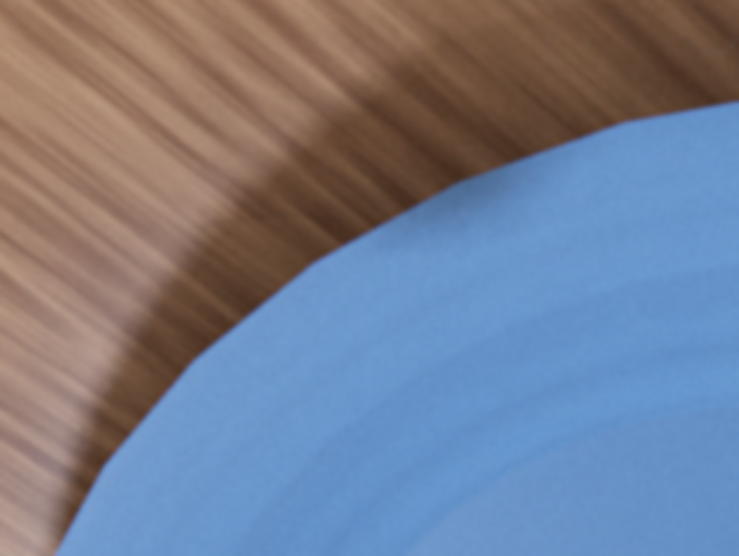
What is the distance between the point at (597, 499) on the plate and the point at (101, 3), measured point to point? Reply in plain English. The vector from the point at (597, 499) on the plate to the point at (101, 3) has a length of 10.5cm.
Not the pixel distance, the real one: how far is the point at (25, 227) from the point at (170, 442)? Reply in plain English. From the point at (25, 227) to the point at (170, 442) it is 4cm.
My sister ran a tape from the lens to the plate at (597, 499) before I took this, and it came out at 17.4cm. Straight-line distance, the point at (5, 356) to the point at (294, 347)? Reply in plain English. The segment joining the point at (5, 356) and the point at (294, 347) has a length of 5.2cm.
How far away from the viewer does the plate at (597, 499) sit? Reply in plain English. The plate at (597, 499) has a depth from the camera of 17.4cm.
